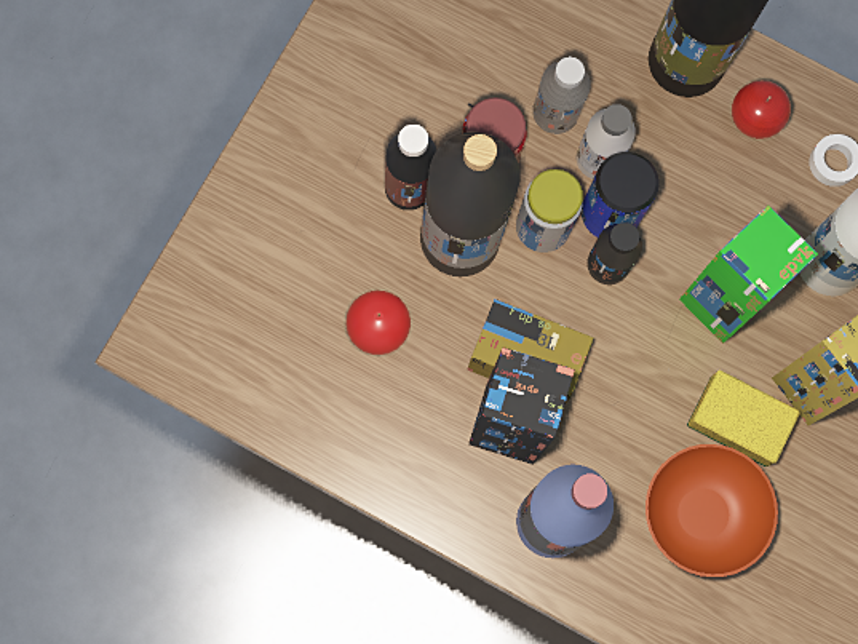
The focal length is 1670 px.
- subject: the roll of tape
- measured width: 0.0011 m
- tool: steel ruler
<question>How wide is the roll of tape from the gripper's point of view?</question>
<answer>I think there's been a mix-up: it looks like 0.06 m, not 0.0011 m.</answer>
